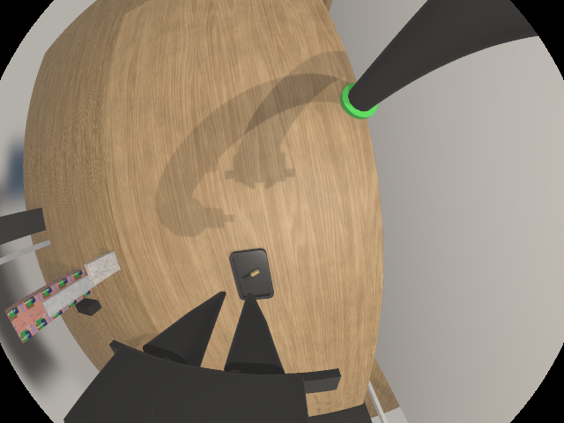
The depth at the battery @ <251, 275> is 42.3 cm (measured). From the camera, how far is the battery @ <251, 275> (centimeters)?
42.3 centimeters
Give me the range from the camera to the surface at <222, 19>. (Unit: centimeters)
33 centimeters
